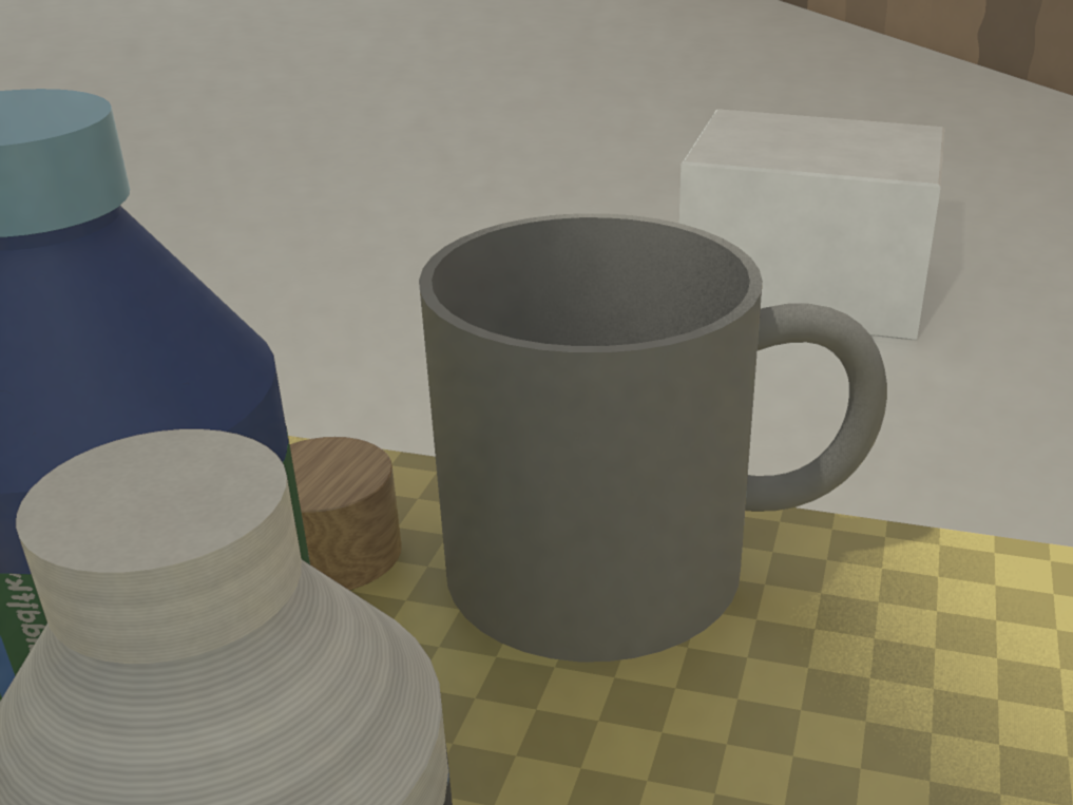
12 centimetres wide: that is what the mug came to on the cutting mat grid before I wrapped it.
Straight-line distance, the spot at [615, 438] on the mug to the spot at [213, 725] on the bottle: 14.4 centimetres.
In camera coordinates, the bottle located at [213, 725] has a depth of 14.2 centimetres.
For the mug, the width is 12 centimetres.
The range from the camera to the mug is 27.2 centimetres.
